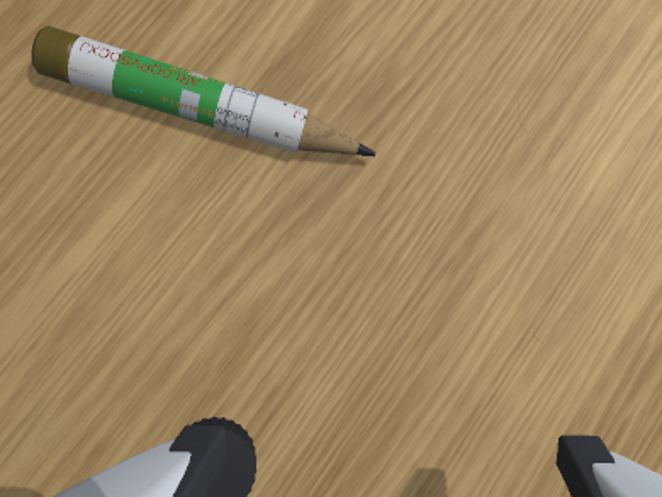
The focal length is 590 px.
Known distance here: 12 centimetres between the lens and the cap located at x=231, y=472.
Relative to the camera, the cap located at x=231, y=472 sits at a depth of 12 centimetres.
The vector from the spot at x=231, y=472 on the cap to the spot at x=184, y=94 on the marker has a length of 8 centimetres.
